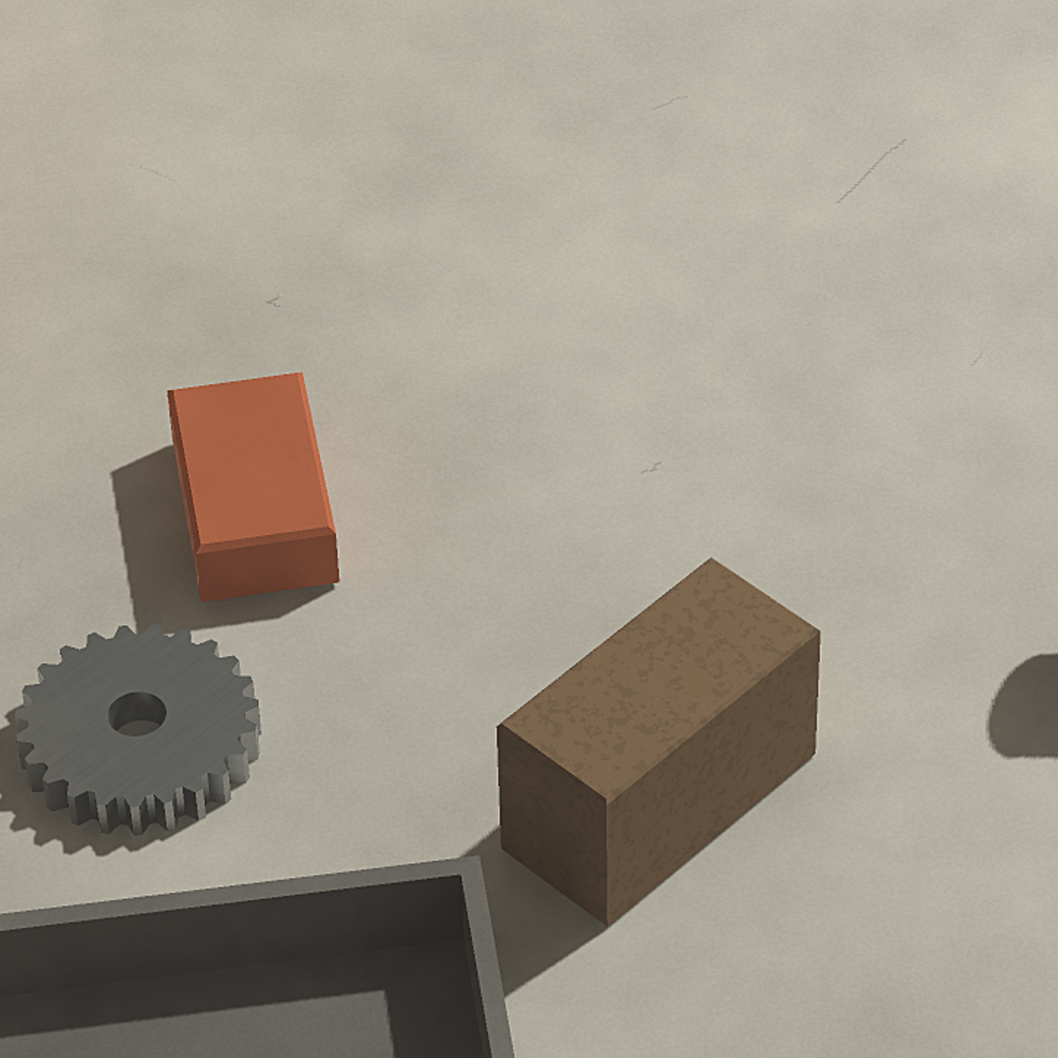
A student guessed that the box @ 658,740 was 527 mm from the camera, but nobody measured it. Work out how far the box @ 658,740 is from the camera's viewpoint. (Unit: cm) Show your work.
Physical size ≈ 7.6 cm
Endpoints: (515, 857), (801, 618)
Size in the image = √((801 − 515)² + (857 − 618)²) = 373 px
Focal length ≈ 4550 px
Distance from the camera = focal length × physical size / size in the image = 4550 × 7.6 / 373 = 92.7 cm
